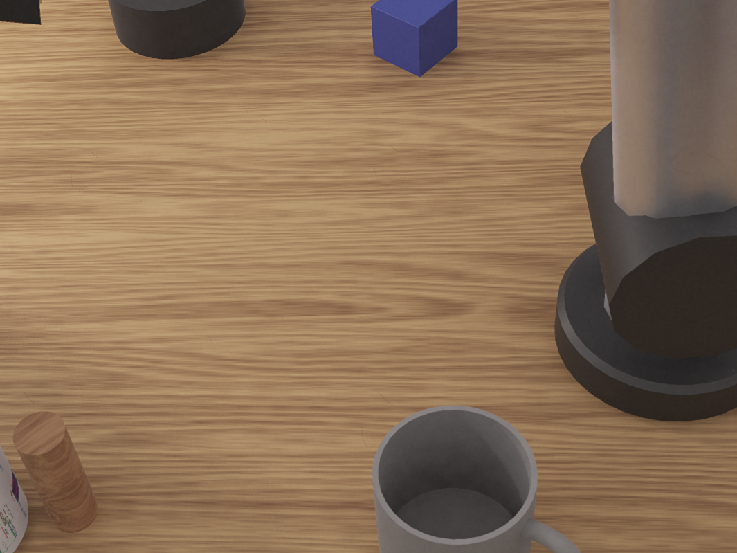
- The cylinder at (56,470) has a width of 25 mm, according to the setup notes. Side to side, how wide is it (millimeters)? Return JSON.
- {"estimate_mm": 25}
